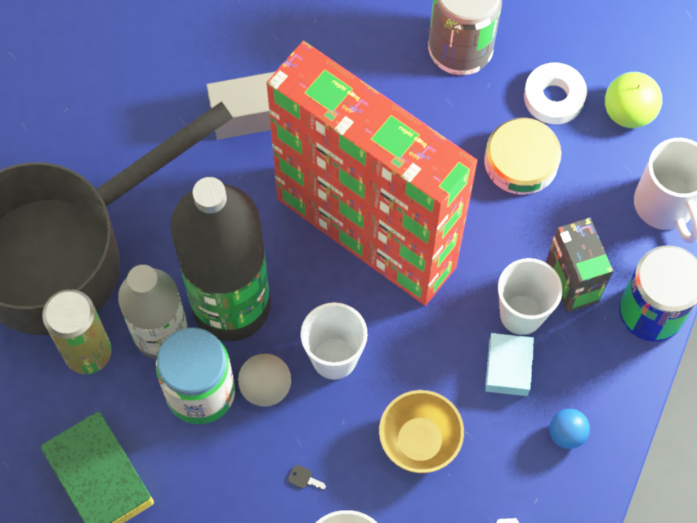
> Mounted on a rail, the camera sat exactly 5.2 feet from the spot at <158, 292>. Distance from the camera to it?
5.2 feet.
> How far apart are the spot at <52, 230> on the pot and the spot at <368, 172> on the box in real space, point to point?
~1.4 feet.
